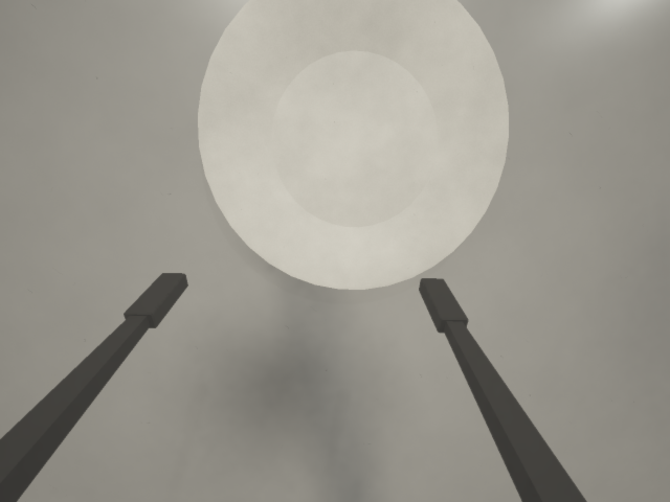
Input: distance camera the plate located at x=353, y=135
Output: It's 237 millimetres away.
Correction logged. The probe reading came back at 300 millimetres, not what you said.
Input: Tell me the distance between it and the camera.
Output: You said it's 300 millimetres.
